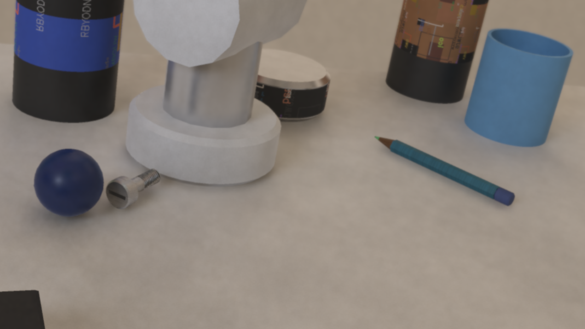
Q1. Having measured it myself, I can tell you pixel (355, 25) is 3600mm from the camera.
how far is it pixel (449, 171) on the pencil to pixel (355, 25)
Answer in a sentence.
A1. I get 3041mm.

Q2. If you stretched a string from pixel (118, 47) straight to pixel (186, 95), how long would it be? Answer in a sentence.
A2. I get 89mm.

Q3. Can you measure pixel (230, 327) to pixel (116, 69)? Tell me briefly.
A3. 254mm

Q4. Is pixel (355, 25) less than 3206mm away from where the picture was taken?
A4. no

